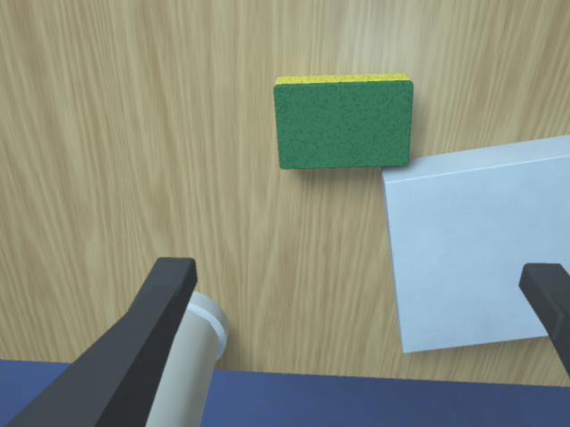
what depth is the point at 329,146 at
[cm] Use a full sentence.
The point at 329,146 has a depth from the camera of 33.4 cm.
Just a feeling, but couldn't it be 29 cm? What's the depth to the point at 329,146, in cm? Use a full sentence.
Seen from the camera, the point at 329,146 lies at a depth of 33.4 cm.
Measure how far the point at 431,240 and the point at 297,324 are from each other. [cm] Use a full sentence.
Between the point at 431,240 and the point at 297,324, the distance is 16.5 cm.
